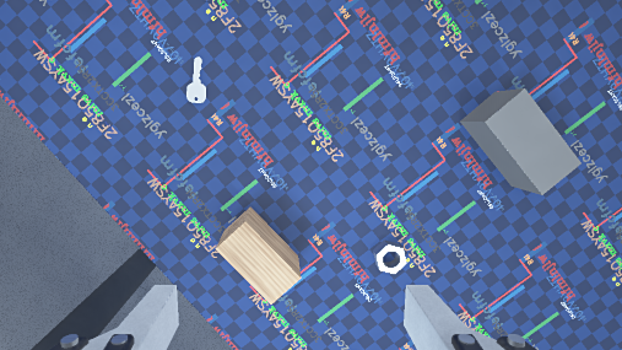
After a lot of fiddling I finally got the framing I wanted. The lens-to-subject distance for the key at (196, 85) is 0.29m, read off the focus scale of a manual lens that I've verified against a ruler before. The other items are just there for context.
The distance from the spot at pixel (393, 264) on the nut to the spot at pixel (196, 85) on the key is 0.226m.
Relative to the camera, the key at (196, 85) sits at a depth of 0.29m.
